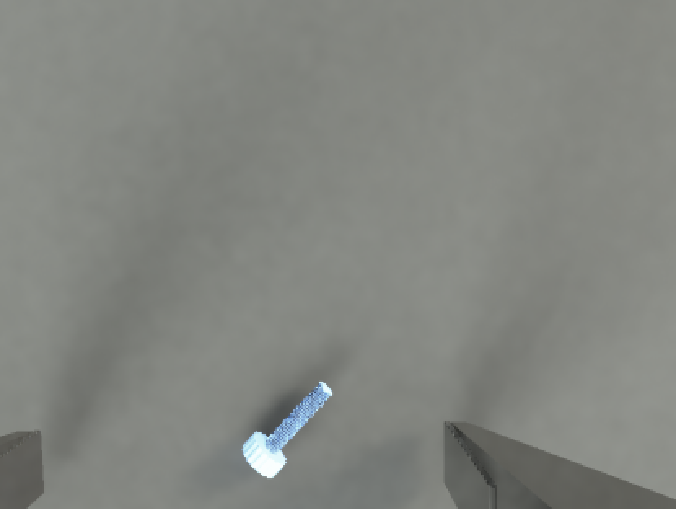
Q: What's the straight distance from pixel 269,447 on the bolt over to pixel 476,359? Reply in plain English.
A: A straight line from pixel 269,447 on the bolt to pixel 476,359 would be 5.1 centimeters long.
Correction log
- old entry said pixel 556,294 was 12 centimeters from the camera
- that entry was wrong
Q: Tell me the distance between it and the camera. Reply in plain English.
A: Seen from the camera, pixel 556,294 lies at a depth of 11.6 centimeters.
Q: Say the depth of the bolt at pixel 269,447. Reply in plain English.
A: Along the camera's viewing axis, the bolt at pixel 269,447 is 10.7 centimeters out.
